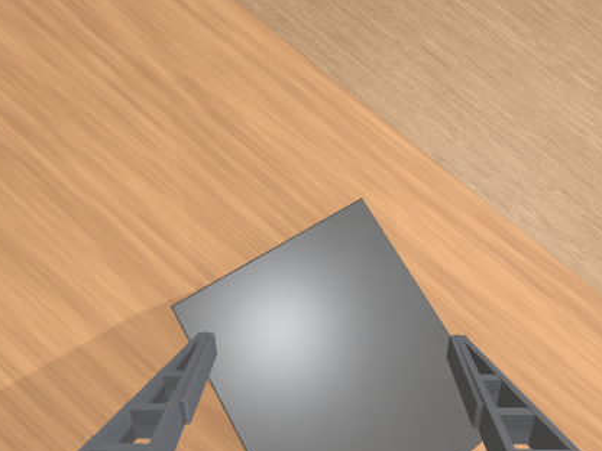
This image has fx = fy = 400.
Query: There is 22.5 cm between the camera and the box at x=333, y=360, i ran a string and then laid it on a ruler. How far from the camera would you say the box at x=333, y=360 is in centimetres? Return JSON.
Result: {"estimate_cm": 22.5}
